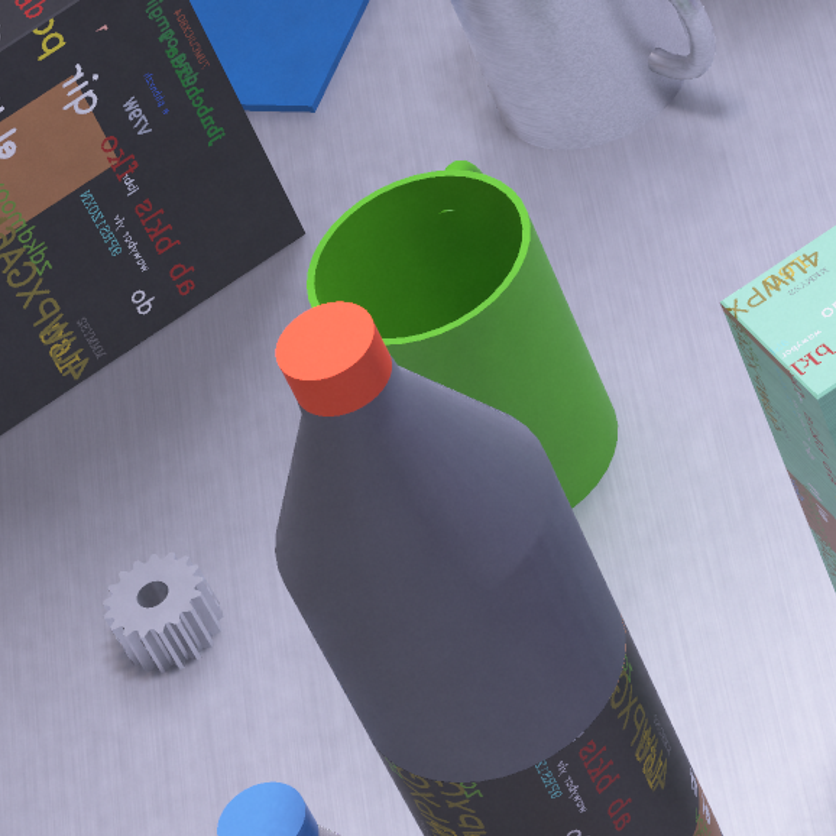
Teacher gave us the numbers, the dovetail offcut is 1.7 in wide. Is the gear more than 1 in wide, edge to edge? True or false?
True.
